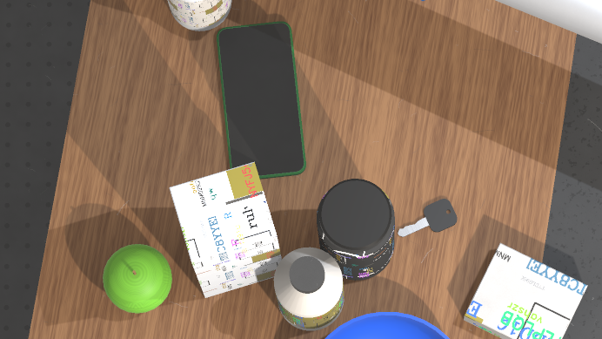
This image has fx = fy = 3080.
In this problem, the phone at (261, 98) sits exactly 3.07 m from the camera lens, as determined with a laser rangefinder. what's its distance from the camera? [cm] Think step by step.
Distance from the camera = 307.0 cm (given)
There's nothing to calculate: the depth is 307.0 cm.
